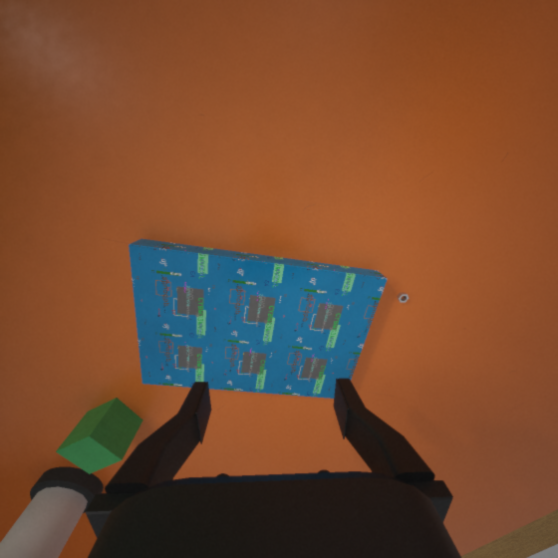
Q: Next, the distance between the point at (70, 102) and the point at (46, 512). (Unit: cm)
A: 48.3
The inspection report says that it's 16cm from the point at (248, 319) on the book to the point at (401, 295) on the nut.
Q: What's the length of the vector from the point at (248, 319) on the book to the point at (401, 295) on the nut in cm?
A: 16
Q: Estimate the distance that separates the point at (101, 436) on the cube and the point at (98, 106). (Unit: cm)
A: 31.8
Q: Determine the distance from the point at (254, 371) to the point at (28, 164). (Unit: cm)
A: 26.9
